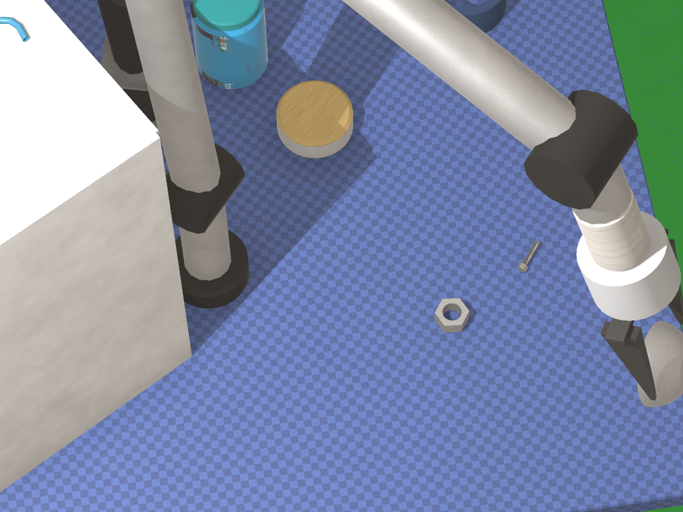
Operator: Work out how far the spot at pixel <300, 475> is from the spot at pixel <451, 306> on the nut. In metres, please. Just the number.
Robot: 0.25
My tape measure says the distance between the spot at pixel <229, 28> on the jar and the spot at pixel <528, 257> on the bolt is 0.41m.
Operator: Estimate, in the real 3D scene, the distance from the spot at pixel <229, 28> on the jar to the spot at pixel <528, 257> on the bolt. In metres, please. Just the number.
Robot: 0.41
